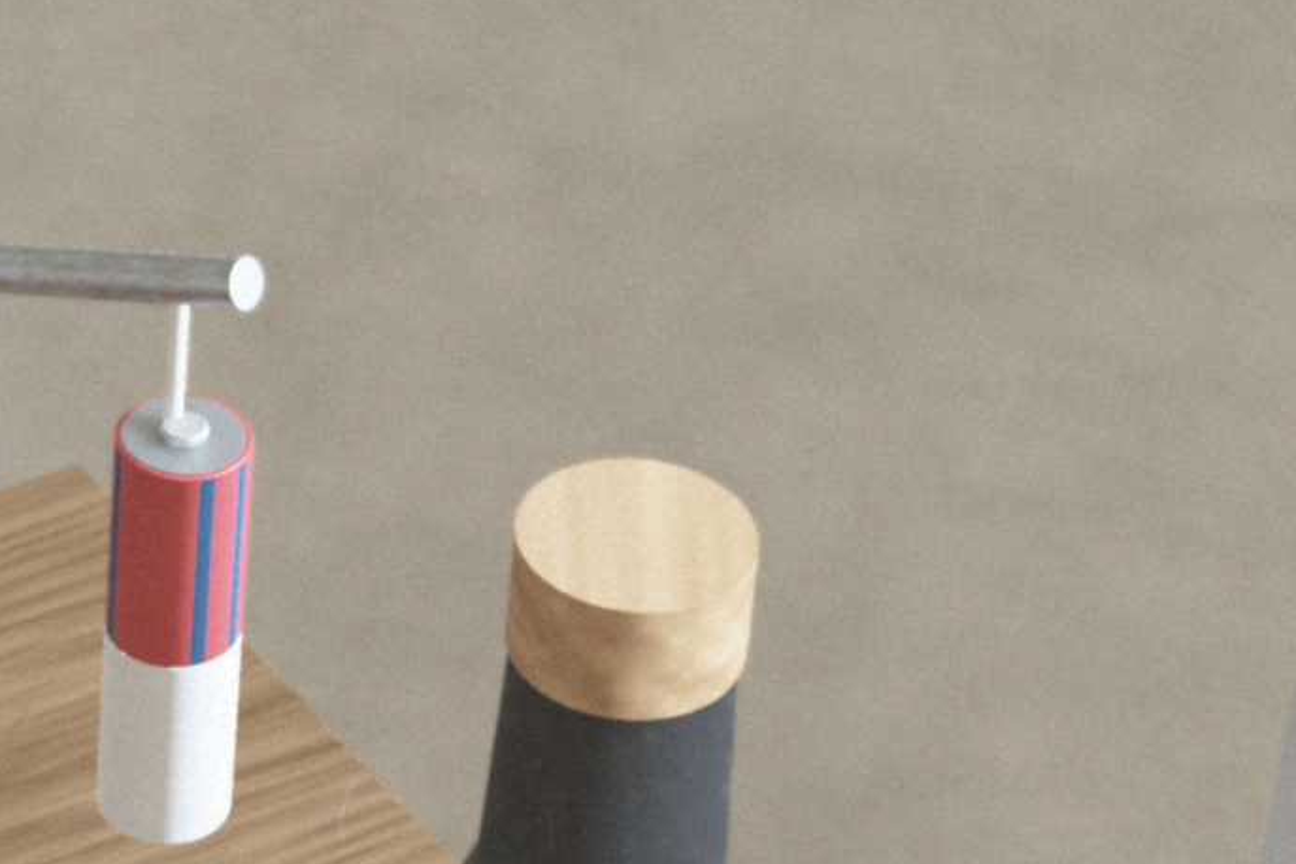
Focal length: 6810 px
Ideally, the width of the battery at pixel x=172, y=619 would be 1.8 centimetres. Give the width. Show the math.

Depth ≈ 70.9 cm
Edge pixels: (107, 615), (240, 622)
Span in pixels = sqrt((240 - 107)^2 + (622 - 615)^2) = 133 px
True span = depth * span in pixels / focal length = 70.9 * 133 / 6810 = 1.4 cm
